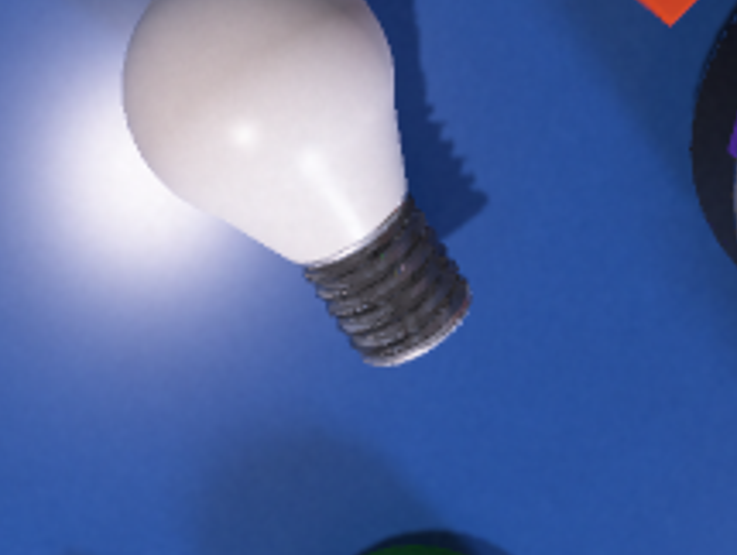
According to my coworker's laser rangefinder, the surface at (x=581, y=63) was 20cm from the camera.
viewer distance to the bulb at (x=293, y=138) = 16.2cm.
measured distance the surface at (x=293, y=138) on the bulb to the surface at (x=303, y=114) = 0.4cm.
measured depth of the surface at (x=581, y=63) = 20cm.
